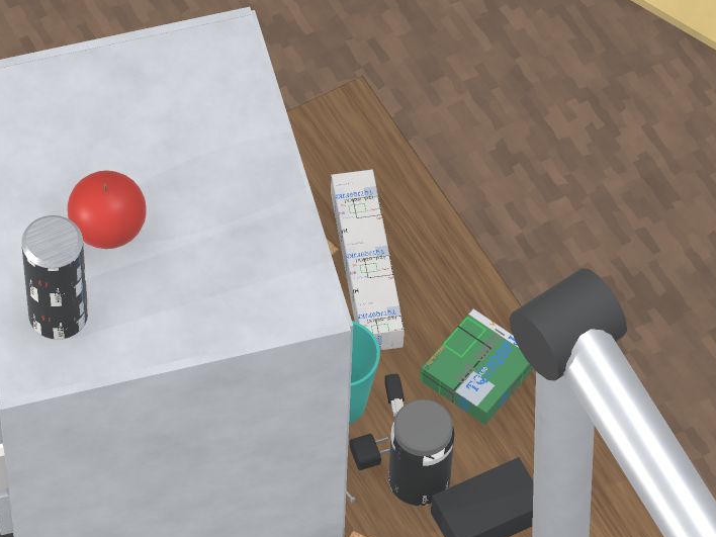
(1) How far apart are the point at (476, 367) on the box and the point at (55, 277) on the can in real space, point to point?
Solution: The distance is about 0.7 m.
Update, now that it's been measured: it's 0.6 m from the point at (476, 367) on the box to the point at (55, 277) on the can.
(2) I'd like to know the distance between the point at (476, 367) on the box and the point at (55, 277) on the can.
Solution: I'll go with the given 0.6 m.
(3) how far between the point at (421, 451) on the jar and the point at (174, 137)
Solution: It comes to 0.4 m.
